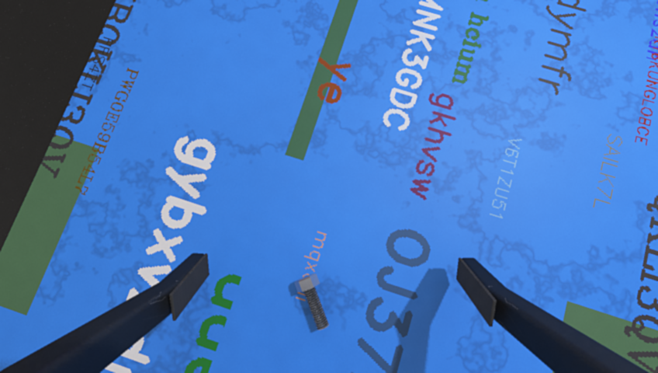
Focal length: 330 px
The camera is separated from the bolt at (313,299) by 15 cm.
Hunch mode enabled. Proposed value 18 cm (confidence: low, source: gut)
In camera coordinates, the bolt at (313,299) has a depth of 15 cm.
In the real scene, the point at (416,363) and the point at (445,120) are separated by 12 cm, point to point.
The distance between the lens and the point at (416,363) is 15 cm.
